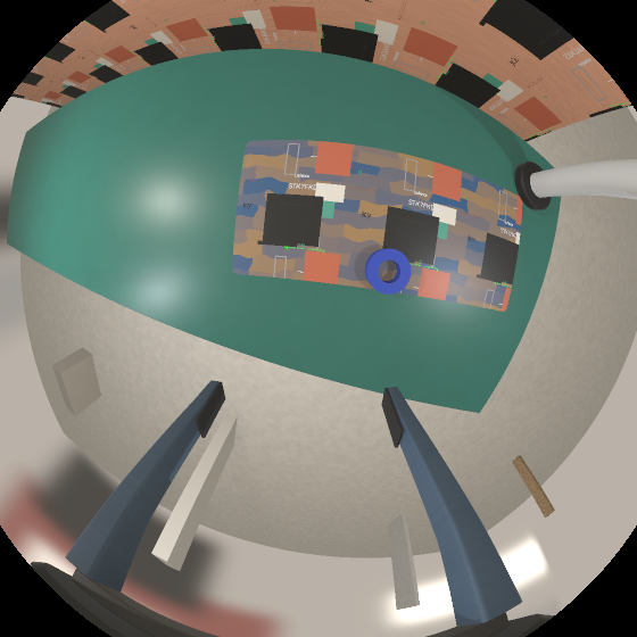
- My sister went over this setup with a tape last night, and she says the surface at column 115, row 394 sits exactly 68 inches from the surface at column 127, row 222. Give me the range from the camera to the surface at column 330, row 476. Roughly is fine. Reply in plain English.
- The scene depth at the surface at column 330, row 476 is 50 inches.
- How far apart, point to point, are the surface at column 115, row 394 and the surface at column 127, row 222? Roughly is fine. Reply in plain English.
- A straight line from the surface at column 115, row 394 to the surface at column 127, row 222 would be 68 inches long.
